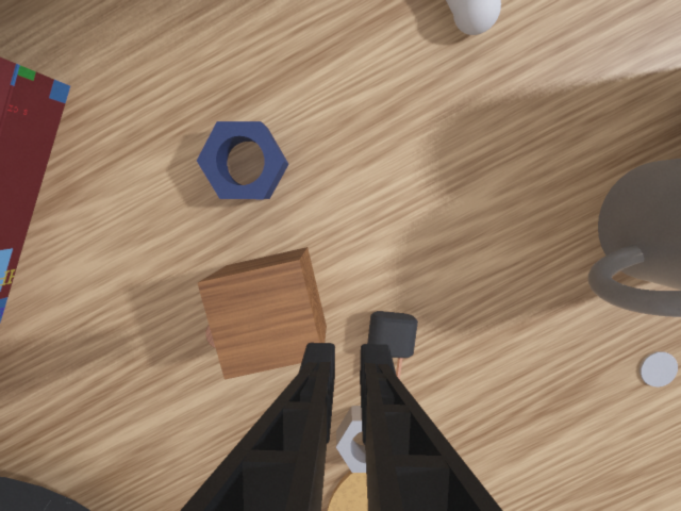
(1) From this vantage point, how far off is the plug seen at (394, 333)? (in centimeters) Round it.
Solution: 22 cm
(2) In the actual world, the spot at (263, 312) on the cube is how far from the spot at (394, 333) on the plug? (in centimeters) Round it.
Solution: 8 cm
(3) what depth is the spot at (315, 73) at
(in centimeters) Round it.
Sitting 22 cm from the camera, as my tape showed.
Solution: 22 cm
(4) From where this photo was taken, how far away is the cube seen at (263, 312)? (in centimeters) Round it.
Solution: 19 cm
